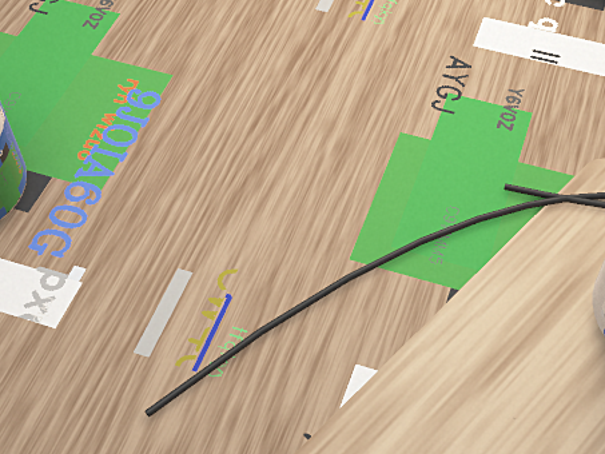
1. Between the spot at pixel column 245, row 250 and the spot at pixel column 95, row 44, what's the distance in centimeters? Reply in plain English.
About 17.9 cm.
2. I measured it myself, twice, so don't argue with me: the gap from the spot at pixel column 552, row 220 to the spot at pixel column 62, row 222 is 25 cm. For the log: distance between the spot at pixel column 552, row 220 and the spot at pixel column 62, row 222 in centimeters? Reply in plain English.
Straight line: 25 cm.
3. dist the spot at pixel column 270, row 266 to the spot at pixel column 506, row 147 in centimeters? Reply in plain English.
Straight line: 14.8 cm.
